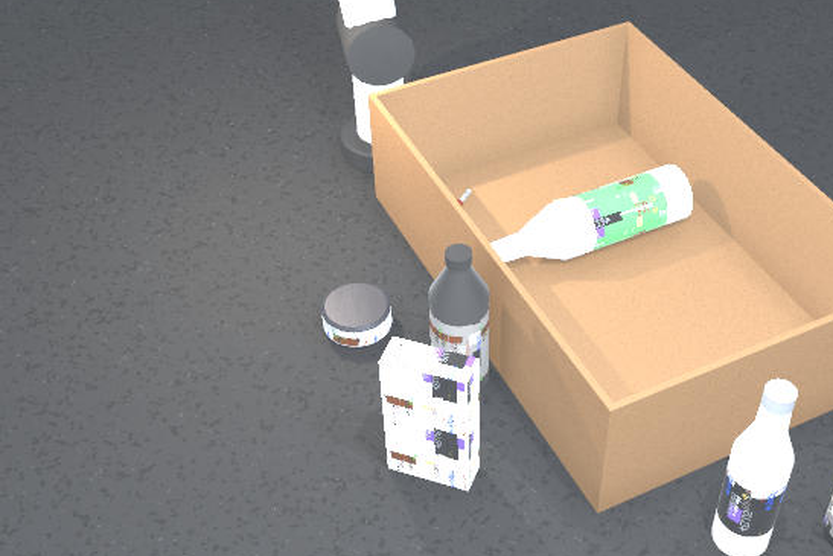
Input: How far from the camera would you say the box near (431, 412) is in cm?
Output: roughly 117.2cm
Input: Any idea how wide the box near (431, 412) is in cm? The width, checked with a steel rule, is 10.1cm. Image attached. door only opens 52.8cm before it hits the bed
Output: 10.1cm
